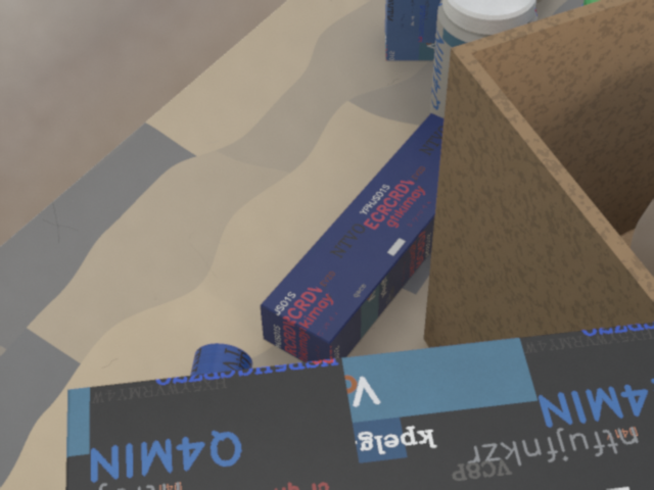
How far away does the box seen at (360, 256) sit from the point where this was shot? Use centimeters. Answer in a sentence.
That's 65.3cm.
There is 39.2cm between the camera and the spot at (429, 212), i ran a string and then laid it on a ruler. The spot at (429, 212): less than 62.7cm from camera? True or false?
True
